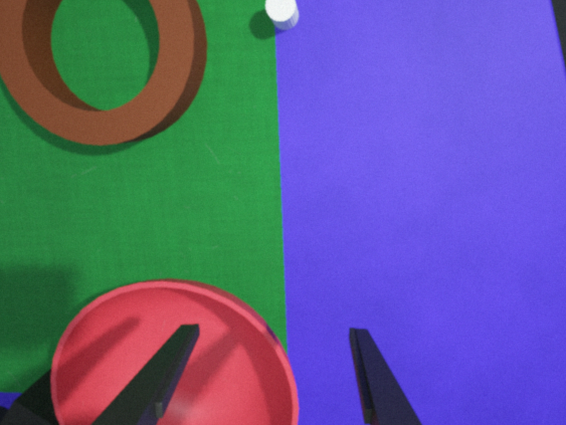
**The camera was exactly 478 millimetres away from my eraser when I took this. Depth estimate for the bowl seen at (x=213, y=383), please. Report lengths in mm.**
282mm

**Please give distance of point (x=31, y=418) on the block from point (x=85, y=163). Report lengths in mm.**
158mm

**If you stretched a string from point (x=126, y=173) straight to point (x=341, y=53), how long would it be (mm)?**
147mm

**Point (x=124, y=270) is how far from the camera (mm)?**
276mm

